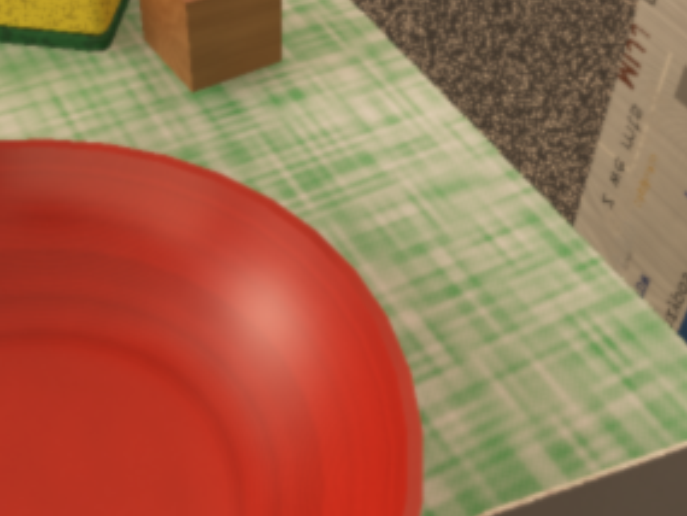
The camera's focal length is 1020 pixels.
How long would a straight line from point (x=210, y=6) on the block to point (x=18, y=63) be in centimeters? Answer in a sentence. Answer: The 3D distance between point (x=210, y=6) on the block and point (x=18, y=63) comes to 6.8 centimetres.
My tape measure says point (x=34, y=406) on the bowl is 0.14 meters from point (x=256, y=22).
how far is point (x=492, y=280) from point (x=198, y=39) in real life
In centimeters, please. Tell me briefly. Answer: The straight-line distance between point (x=198, y=39) and point (x=492, y=280) is 11.5 centimetres.
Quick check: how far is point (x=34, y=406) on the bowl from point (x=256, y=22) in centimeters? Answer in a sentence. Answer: Between point (x=34, y=406) on the bowl and point (x=256, y=22), the distance is 14 centimetres.
